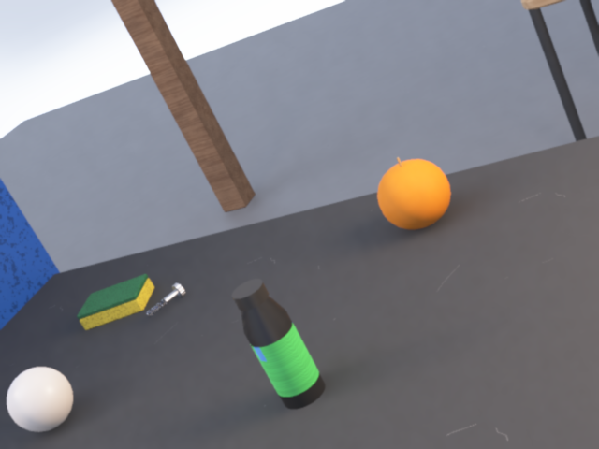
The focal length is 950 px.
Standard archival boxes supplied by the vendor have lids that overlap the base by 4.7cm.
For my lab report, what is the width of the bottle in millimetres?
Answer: About 41 millimetres
